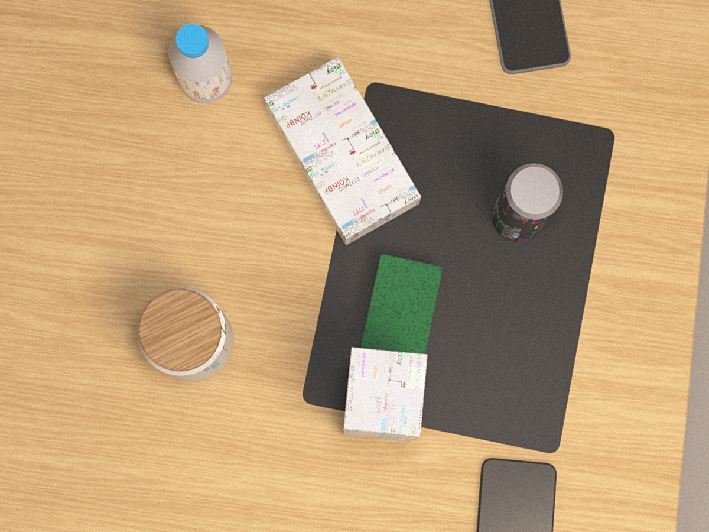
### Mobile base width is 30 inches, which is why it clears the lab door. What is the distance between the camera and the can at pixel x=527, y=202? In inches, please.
49.3 inches

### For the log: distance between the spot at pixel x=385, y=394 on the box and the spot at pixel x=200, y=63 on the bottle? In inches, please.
14.8 inches

